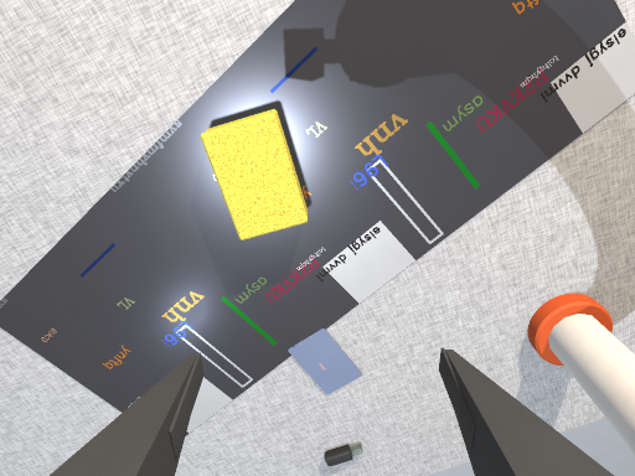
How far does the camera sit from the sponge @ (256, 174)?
0.407 m.
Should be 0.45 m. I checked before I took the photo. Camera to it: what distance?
0.45 m.
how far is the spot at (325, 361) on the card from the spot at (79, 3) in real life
0.492 m.
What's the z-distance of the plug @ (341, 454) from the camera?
0.643 m.
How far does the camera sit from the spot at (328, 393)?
0.615 m.
